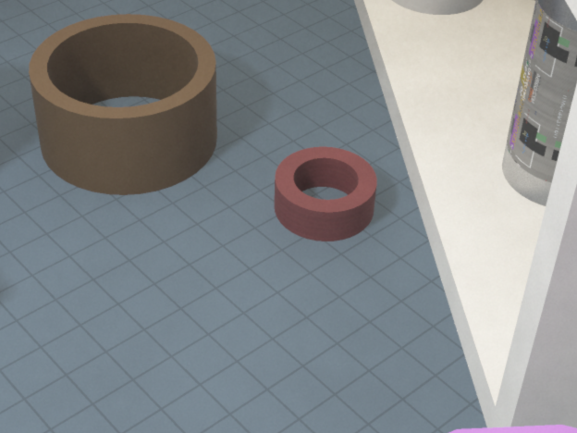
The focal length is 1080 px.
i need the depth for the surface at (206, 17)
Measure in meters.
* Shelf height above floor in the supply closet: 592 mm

Somewhere near 0.674 meters.

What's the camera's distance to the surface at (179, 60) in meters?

It's 0.58 meters away.

